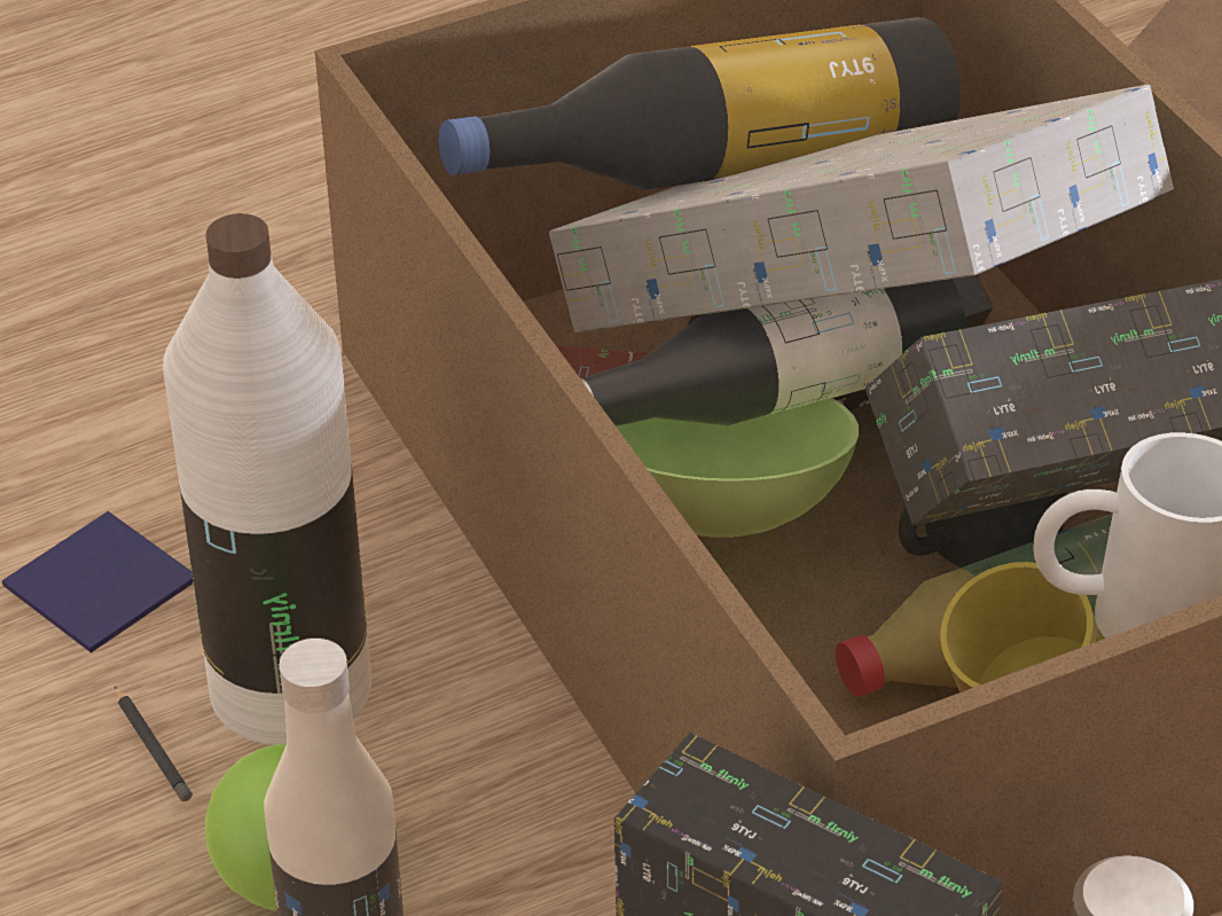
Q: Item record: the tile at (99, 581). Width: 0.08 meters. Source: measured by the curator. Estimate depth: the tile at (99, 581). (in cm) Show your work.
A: Real size = 8.0 cm (your figure)
Edge pixels: (45, 617), (152, 544)
Apparent size = √((152 − 45)² + (617 − 544)²) = 130 px
Focal length ≈ 3230 px
Distance = focal length × real size ÷ apparent size = 3230 × 8.0 ÷ 130 = 198.8 cm
